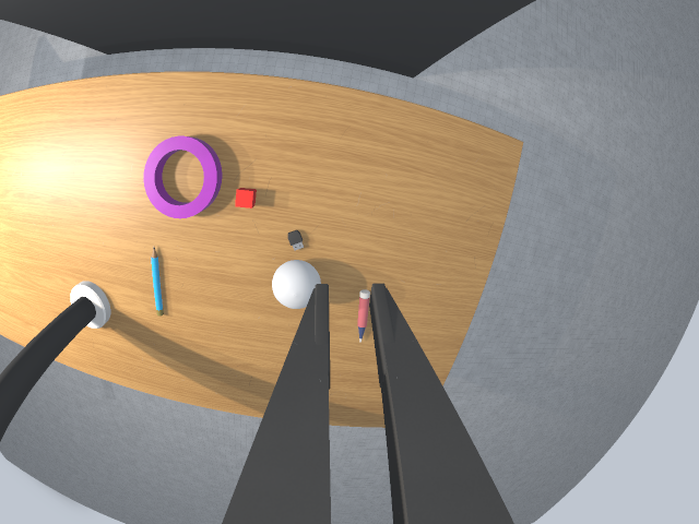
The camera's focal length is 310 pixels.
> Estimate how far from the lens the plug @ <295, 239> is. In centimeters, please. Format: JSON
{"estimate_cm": 41.5}
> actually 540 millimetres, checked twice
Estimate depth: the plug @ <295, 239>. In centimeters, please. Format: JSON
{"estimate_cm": 54}
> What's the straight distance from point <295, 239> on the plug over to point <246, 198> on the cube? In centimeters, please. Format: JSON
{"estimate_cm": 11.5}
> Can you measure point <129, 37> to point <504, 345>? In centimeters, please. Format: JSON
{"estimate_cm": 295.9}
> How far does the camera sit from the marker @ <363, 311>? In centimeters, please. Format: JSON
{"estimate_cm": 59.6}
